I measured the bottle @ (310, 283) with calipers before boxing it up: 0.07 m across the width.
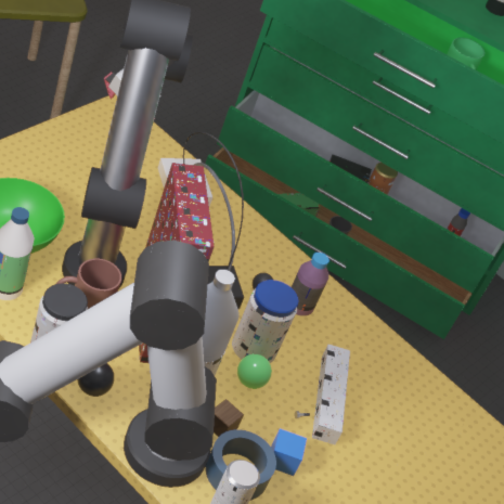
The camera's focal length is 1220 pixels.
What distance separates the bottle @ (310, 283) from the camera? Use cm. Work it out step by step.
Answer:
Physical size = 7.0 cm (from the question)
Edges: (295, 277), (324, 290)
Size in pixels = √((324 - 295)² + (290 - 277)²) = 32 px
Distance from the camera = focal length × physical size / size in pixels = 1220 × 7.0 / 32 = 266.9 cm
